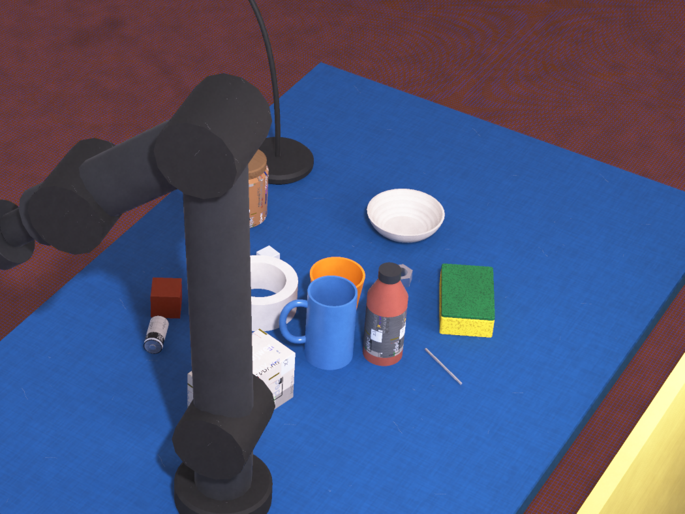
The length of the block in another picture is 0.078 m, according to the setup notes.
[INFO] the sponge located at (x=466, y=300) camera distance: 2.4 m
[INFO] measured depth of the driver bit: 2.3 m
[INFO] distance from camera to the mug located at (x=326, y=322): 2.3 m
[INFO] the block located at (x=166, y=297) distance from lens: 2.4 m
